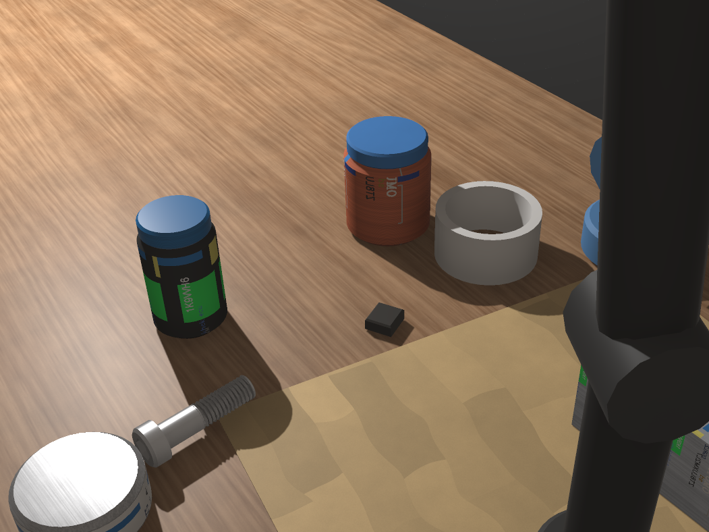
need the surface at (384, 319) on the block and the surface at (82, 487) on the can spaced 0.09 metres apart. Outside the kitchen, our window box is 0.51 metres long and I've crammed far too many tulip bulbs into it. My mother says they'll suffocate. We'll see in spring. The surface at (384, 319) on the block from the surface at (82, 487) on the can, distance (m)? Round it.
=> approximately 0.27 metres
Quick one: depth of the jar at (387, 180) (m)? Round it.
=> approximately 0.8 metres
